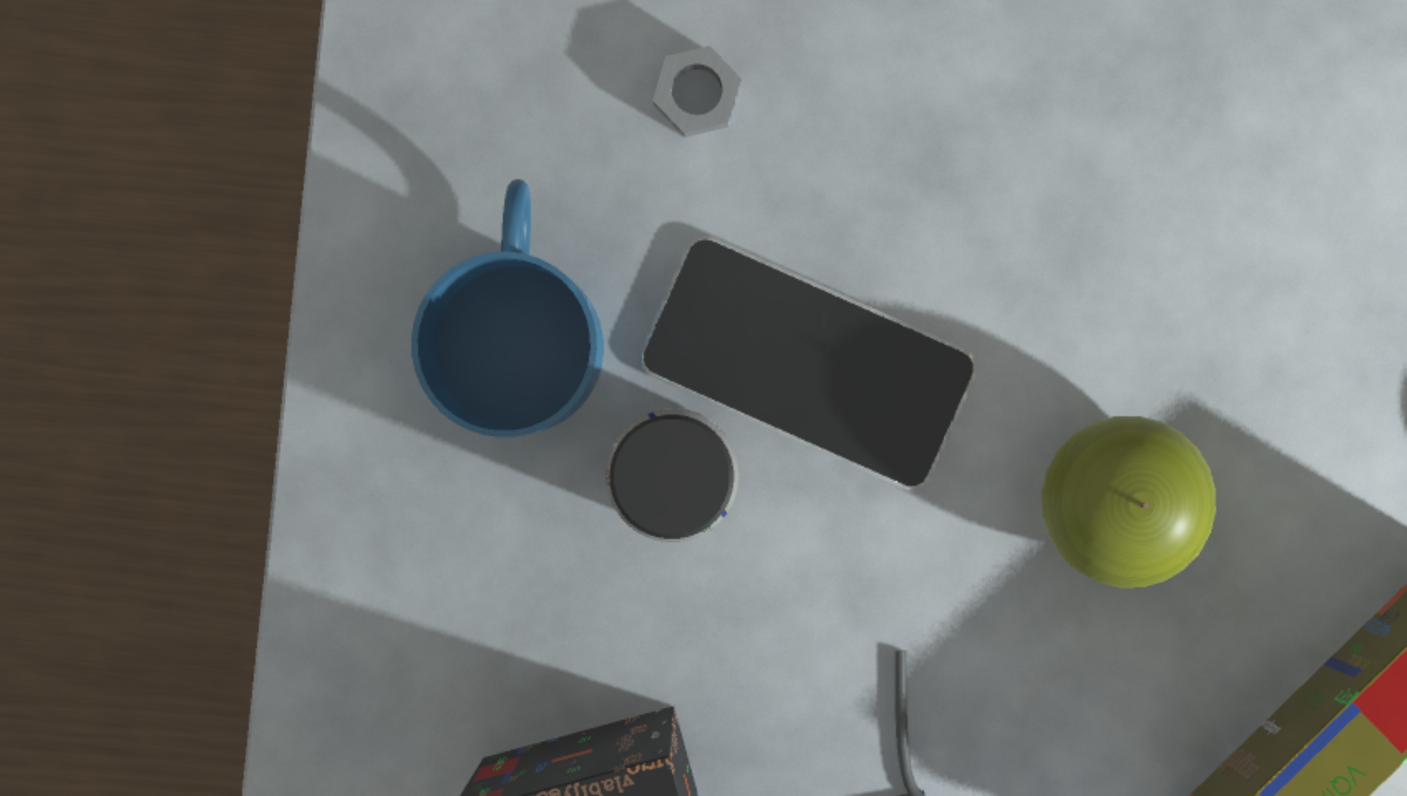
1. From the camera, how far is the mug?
I'd say 122.5 centimetres.
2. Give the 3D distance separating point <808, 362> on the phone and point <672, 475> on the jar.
Close to 14.8 centimetres.
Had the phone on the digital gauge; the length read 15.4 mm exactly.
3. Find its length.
That 15.4 mm doesn't fit this picture. I'd estimate 15.4 centimetres.
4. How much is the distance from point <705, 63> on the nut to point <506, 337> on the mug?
About 16.6 centimetres apart.
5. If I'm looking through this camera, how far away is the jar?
Roughly 109.9 centimetres from the viewpoint.
